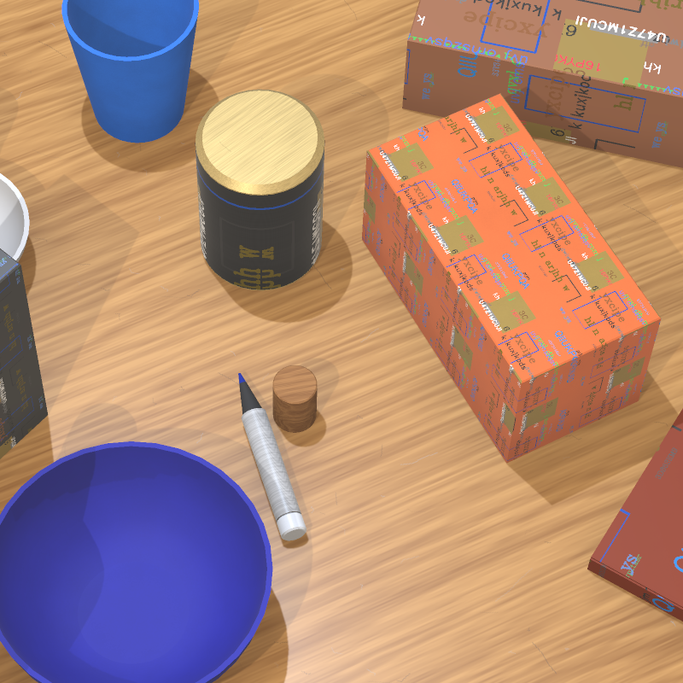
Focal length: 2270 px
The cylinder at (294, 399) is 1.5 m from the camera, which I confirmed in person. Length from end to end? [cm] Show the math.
Depth ~ 150.0 cm (your figure)
Edge pixels: (294, 365), (294, 432)
Size in the image = 432 - 365 = 67 px
Real size = depth * size in the image / focal length = 150.0 * 67 / 2270 = 4.4 cm
